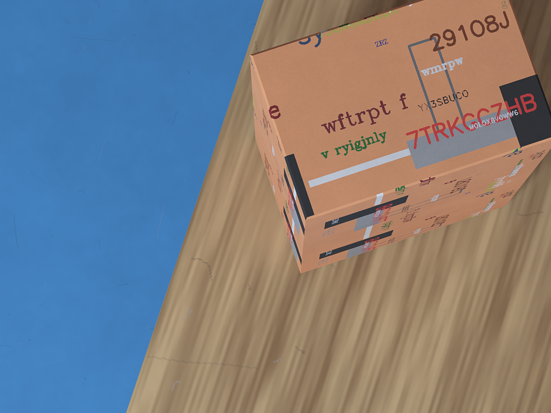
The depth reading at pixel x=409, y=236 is 83.1 centimetres.
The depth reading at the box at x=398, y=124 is 67.3 centimetres.
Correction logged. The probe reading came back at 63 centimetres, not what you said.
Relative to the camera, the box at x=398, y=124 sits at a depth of 63 centimetres.
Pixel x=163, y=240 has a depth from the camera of 152.6 centimetres.
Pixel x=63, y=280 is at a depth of 152.2 centimetres.
